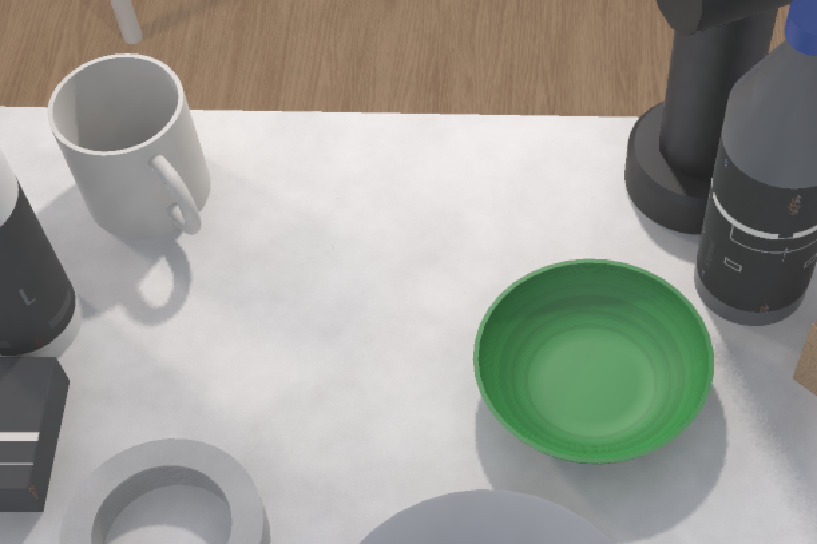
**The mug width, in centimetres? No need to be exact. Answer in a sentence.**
The mug measures 8 centimeters across.

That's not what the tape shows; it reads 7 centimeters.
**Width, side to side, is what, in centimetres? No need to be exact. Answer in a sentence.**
Edge to edge, the mug spans 7 centimeters.

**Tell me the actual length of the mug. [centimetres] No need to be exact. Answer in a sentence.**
Along its longest axis, the mug measures 10 centimeters.

